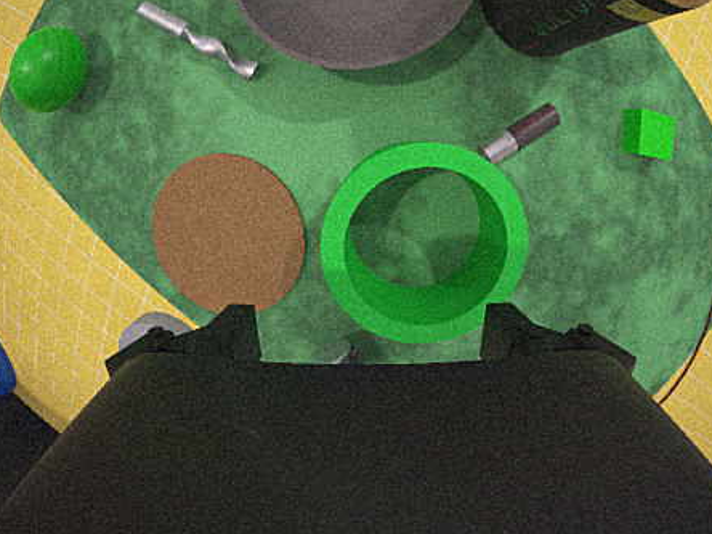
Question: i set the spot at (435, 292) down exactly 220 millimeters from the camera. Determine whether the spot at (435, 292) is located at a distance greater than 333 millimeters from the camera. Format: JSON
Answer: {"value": false}

